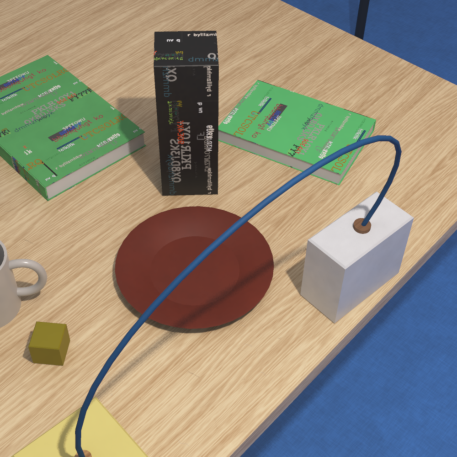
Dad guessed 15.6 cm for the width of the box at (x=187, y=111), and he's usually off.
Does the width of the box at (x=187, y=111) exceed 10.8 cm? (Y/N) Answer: N
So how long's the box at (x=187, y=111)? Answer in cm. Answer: That's around 21.7 cm.
